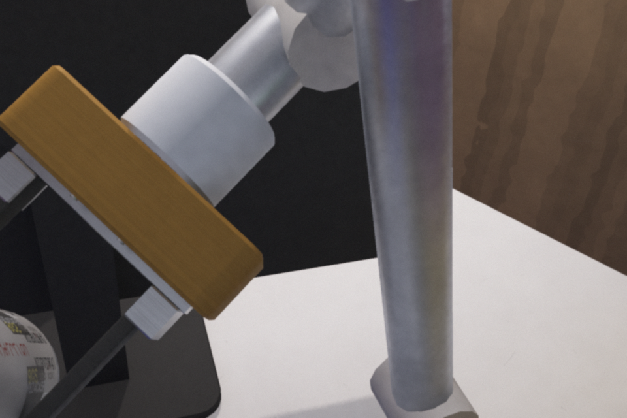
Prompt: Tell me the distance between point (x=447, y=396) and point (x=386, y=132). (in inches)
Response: 11.2 inches.

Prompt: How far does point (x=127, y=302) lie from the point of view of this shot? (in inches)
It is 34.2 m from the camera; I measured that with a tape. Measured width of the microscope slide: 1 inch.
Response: Roughly 34.2 inches. The 34.2 m figure must have the wrong number or unit.

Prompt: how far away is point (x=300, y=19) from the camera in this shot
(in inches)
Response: 17.4 inches.

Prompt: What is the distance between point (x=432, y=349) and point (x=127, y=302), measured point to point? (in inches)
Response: 15.7 inches.

